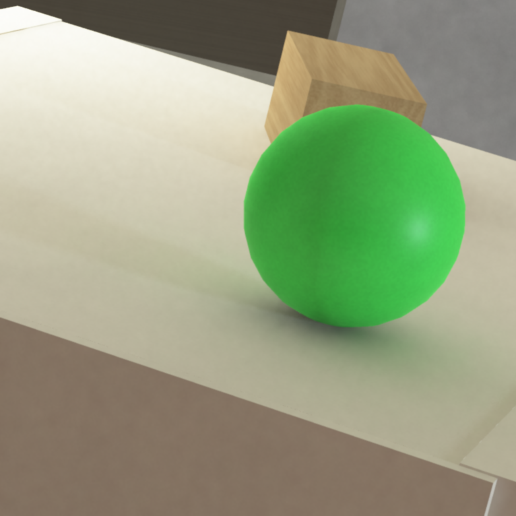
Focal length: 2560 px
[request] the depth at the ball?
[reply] 0.534 m
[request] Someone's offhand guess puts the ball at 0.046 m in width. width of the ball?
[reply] 0.047 m
